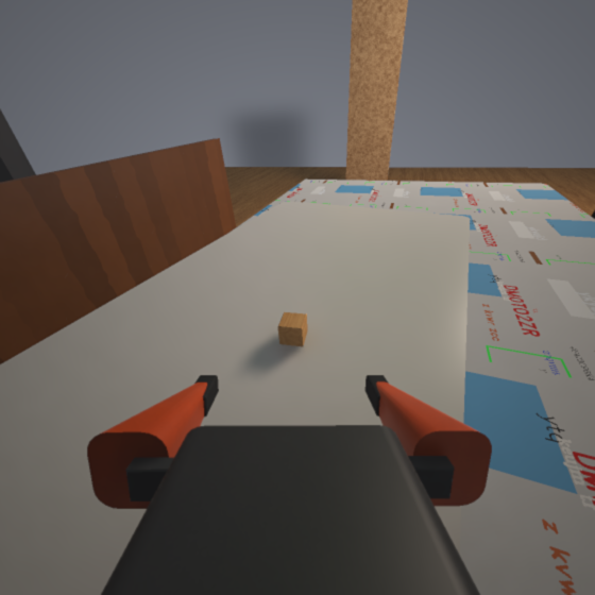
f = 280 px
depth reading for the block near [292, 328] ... 0.256 m.
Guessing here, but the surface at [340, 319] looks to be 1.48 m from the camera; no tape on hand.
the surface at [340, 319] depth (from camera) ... 0.298 m.
